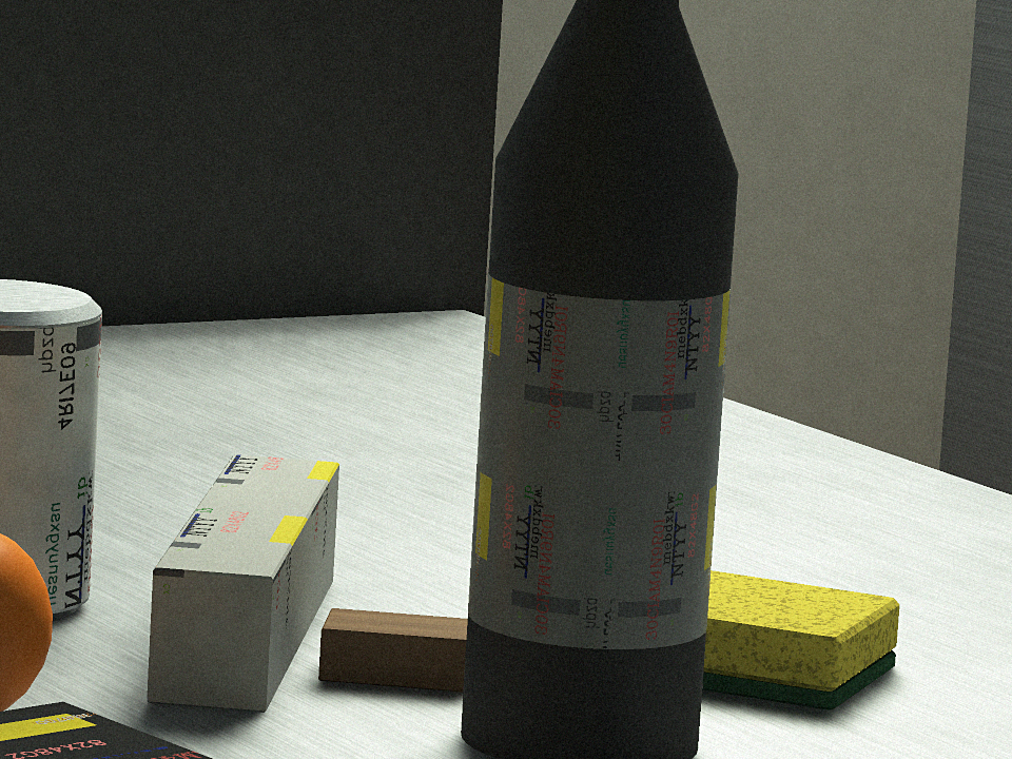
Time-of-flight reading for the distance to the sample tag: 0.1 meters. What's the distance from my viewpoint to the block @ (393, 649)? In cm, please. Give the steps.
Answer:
Physical span ~ 4.8 cm
Opposite edges: (321, 644), (465, 655)
Apparent span = sqrt((465 - 321)**2 + (655 - 644)**2) = 144 px
Focal length ~ 4510 px
Distance from the camera = focal length * physical span / apparent span = 4510 * 4.8 / 144 = 150.3 cm
